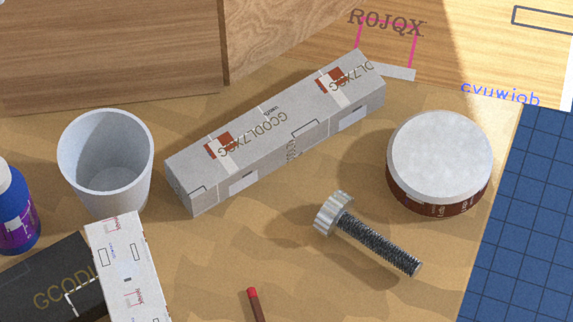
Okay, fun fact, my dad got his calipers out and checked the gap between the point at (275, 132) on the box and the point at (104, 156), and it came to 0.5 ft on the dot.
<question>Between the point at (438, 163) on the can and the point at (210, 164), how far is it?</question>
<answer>Straight line: 0.6 ft.</answer>
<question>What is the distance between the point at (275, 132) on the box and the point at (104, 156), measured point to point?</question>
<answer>I get 0.5 ft.</answer>
